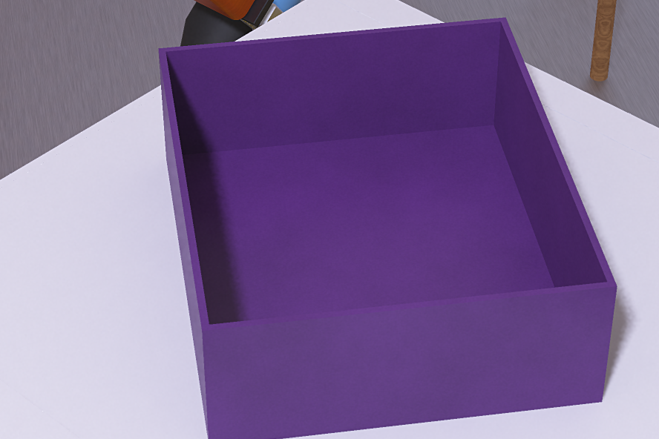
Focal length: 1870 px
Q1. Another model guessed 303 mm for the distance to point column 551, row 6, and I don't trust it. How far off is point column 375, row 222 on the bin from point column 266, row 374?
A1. Between point column 375, row 222 on the bin and point column 266, row 374, the distance is 115 mm.

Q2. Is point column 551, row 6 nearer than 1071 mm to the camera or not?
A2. no

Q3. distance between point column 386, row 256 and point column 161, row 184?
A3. Point column 386, row 256 and point column 161, row 184 are 95 mm apart.

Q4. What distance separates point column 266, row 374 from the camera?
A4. The range from the camera to point column 266, row 374 is 584 mm.

